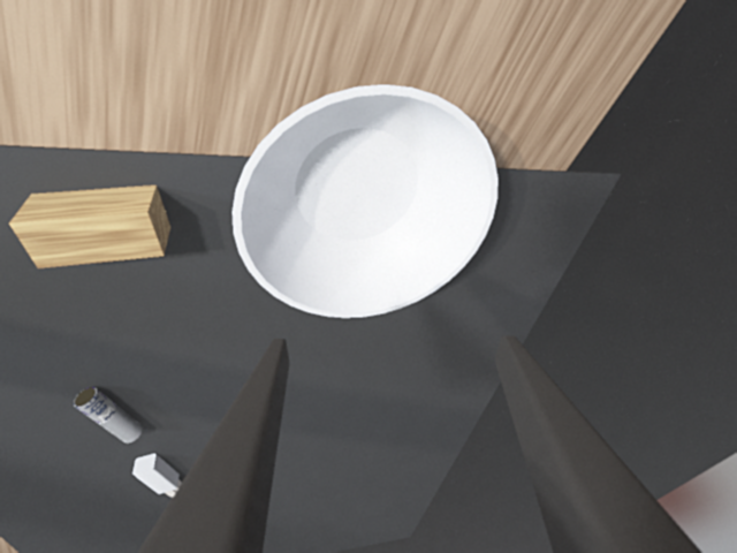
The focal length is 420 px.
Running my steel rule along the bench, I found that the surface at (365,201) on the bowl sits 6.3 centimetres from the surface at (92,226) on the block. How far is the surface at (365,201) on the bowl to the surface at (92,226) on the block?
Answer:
6.3 centimetres
